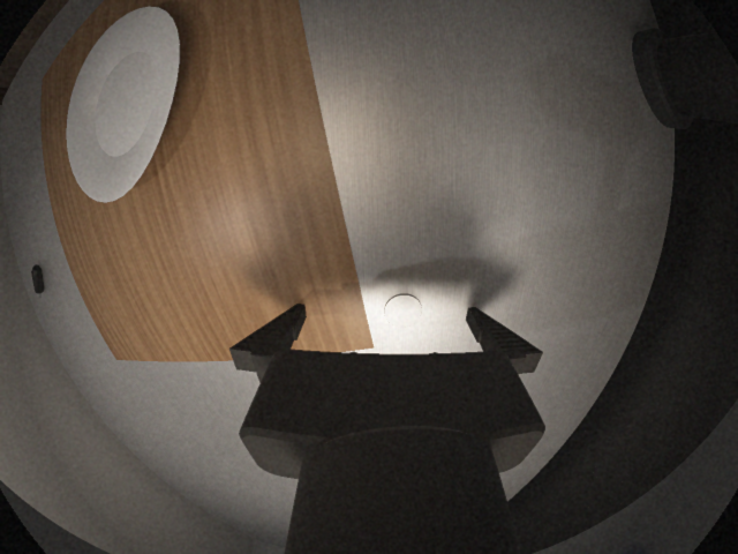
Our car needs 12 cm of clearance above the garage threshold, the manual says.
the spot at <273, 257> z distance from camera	15 cm.
